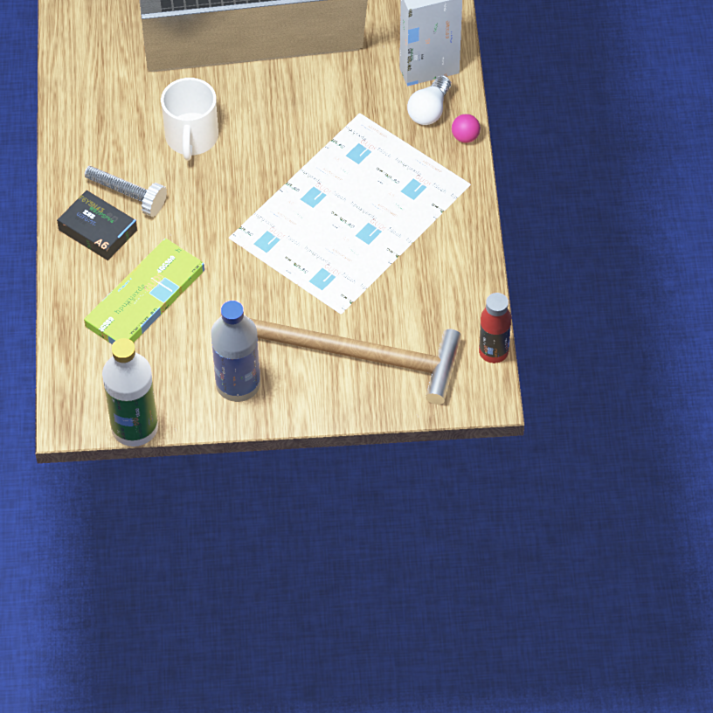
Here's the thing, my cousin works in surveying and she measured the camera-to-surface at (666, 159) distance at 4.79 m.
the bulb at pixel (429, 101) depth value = 3.76 m.
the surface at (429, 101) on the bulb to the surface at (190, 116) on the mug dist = 0.36 m.
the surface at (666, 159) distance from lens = 4.79 m.
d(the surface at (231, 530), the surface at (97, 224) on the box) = 0.85 m.
